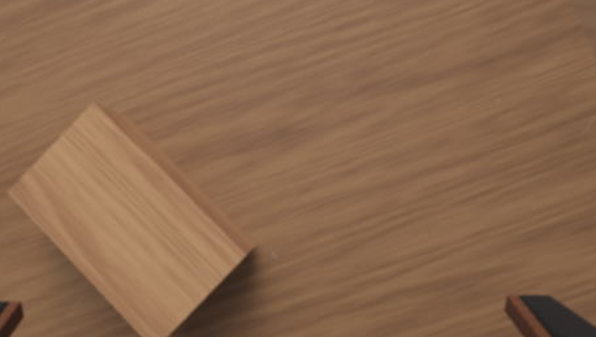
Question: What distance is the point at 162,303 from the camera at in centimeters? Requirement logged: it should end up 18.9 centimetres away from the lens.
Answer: About 18.7 centimetres.

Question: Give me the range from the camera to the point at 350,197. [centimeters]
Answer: About 22.2 centimetres.

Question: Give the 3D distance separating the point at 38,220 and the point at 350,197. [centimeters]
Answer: About 12.8 centimetres.

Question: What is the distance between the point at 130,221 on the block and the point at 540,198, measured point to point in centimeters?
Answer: About 16.8 centimetres.

